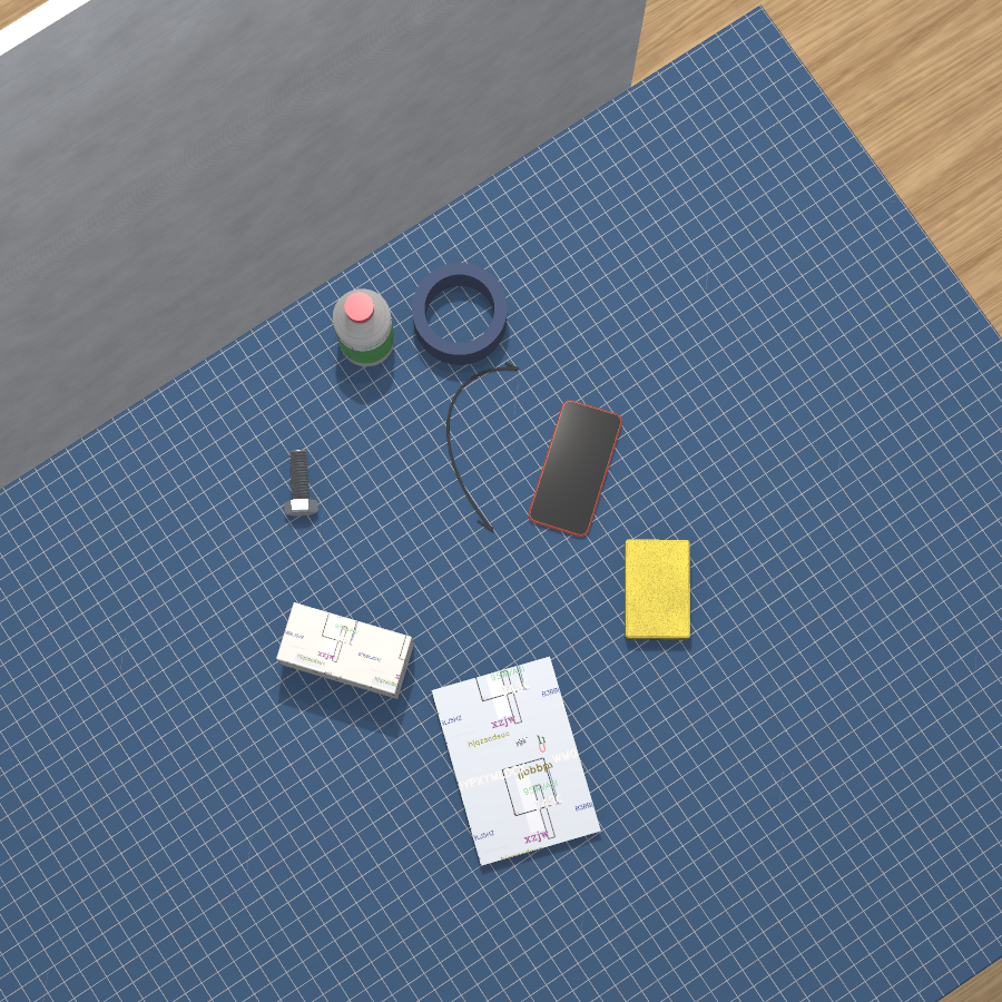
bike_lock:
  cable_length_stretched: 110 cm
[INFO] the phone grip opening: 7 cm.
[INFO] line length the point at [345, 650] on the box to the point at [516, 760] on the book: 22 cm.
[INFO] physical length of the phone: 14 cm.
